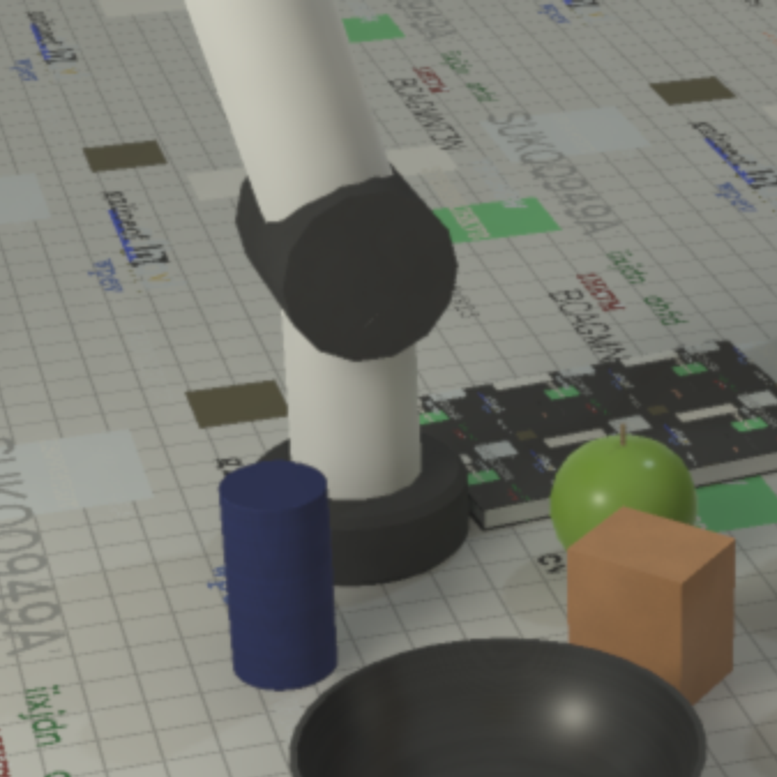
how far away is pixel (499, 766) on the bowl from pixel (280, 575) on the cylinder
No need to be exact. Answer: Roughly 5 inches in a straight line.
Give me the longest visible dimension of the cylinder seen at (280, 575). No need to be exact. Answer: Roughly 4 inches at its longest.
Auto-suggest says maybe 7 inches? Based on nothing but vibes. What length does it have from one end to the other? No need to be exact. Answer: Roughly 4 inches at its longest.
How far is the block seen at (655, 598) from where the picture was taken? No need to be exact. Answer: The camera is 43 inches from the block seen at (655, 598).
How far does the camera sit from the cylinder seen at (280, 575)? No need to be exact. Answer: The depth is 44 inches.
